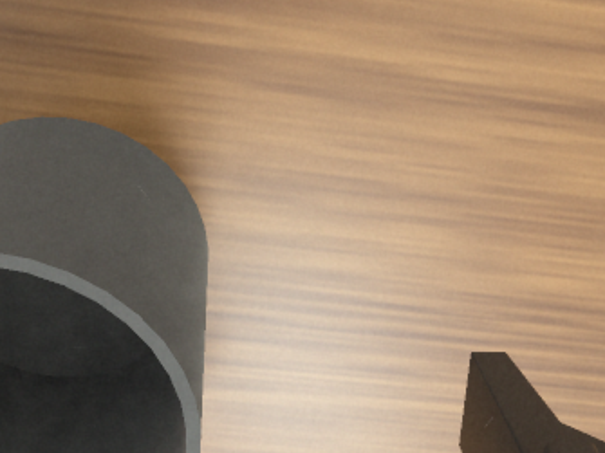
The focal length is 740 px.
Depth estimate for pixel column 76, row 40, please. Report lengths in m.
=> approximately 0.19 m
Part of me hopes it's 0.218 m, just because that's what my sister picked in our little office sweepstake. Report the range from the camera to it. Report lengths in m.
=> approximately 0.19 m
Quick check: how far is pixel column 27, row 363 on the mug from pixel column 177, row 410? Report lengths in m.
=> approximately 0.069 m
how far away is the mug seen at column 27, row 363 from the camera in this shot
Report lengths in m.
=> approximately 0.23 m
